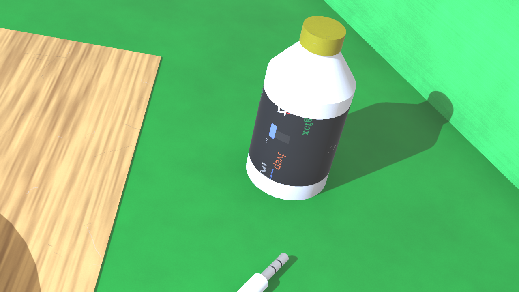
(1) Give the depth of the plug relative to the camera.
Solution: about 48.9 cm
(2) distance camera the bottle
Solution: about 51.4 cm
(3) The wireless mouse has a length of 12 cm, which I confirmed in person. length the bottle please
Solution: about 14.2 cm
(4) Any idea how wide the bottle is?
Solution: about 6.3 cm
